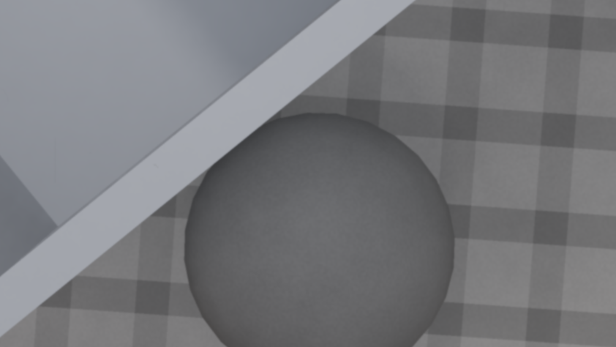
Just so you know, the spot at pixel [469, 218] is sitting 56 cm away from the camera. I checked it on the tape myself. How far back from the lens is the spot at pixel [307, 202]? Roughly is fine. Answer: 50 cm
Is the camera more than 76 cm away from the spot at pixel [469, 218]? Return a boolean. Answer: False
